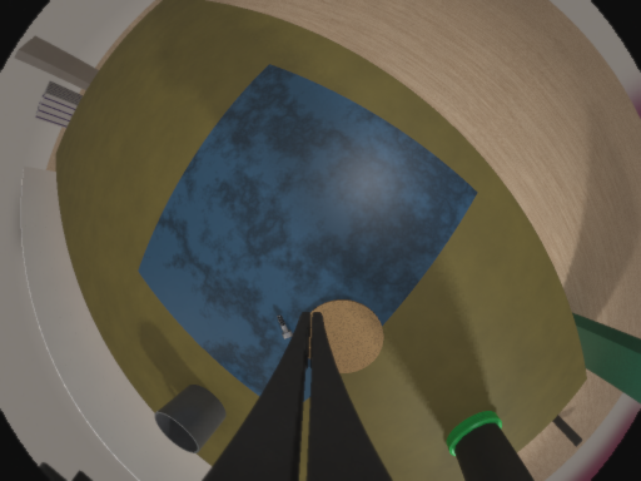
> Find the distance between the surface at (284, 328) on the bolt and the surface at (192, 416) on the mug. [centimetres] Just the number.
19
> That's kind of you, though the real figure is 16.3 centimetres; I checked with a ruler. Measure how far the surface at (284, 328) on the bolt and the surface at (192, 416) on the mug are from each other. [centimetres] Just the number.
16.3
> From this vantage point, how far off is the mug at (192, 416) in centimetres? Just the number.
16.8
